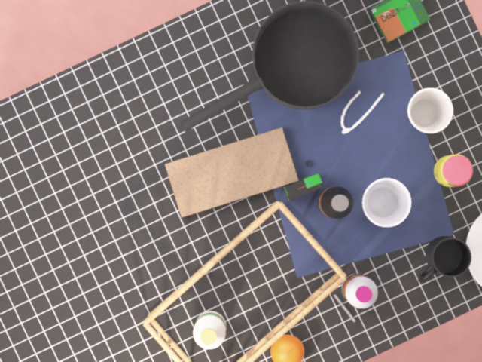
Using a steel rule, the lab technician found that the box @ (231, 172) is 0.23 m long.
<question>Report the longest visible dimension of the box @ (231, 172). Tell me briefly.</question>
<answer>0.23 m, going by the figure you gave.</answer>
